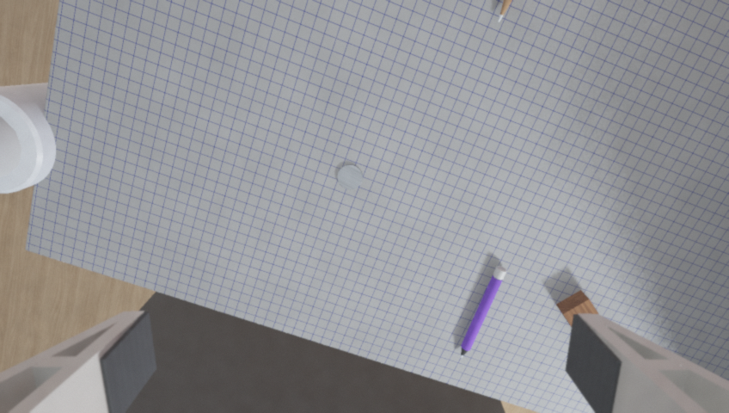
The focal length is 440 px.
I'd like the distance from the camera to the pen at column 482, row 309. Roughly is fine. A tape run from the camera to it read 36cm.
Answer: 36cm.
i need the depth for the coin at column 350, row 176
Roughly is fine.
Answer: 33cm.
